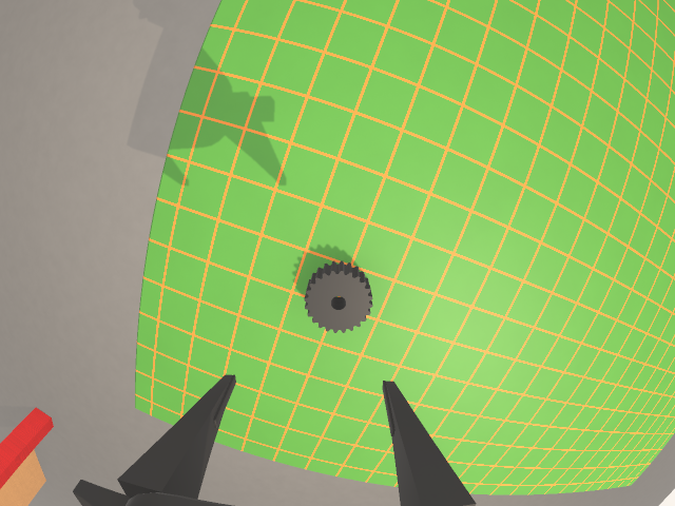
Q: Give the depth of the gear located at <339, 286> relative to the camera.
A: about 22.7 cm
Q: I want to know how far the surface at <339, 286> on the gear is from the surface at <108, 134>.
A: about 125 cm
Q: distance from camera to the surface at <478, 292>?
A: about 25.1 cm
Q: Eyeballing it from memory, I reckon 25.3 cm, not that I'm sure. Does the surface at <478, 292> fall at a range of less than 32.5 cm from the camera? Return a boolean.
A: true
